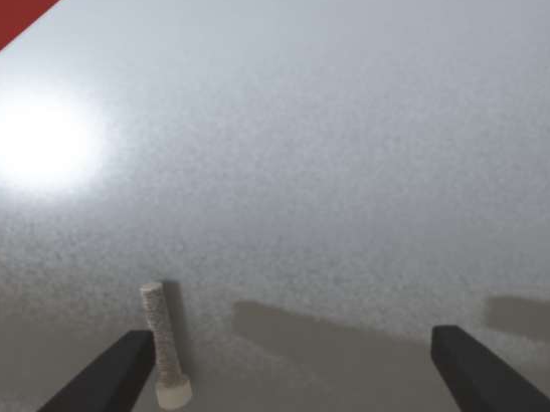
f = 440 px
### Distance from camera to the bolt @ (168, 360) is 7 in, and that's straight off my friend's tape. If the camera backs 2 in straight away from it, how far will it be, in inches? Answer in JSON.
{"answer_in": 9}

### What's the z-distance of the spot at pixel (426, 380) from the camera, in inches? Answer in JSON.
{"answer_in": 7.3}

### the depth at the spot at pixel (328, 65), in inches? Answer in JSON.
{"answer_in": 6.5}

